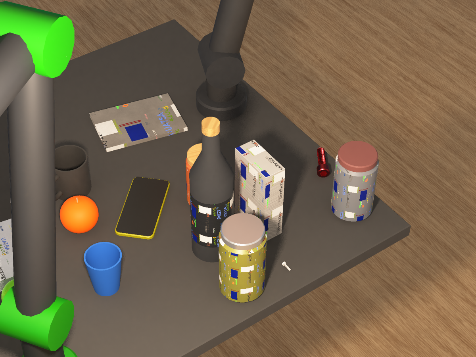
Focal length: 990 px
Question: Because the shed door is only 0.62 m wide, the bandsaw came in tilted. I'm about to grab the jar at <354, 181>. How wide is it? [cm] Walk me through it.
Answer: Distance from the camera ≈ 180.5 cm
Endpoints: (333, 178), (375, 183)
Apparent size = √((375 − 333)² + (183 − 178)²) = 42 px
True size = distance from the camera × apparent size / focal length = 180.5 × 42 / 990 = 7.7 cm
